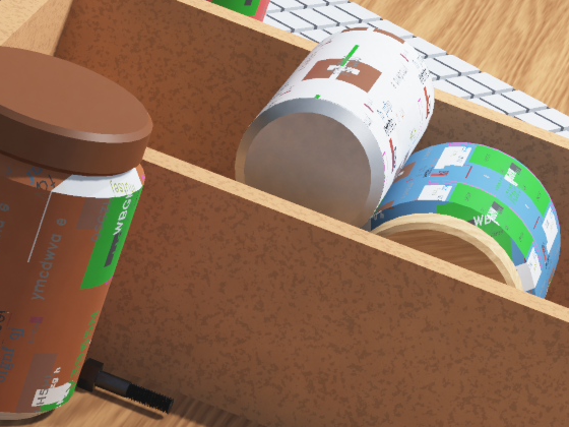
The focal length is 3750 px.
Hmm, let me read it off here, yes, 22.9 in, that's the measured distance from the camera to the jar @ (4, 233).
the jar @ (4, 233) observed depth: 22.9 in
